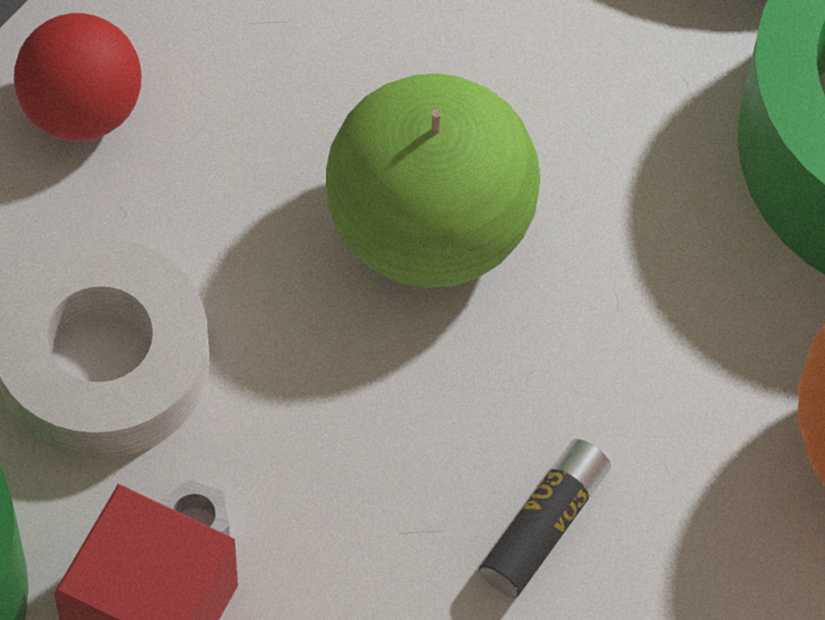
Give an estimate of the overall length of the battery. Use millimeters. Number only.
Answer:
52
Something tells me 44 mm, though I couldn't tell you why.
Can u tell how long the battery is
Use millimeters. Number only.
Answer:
52
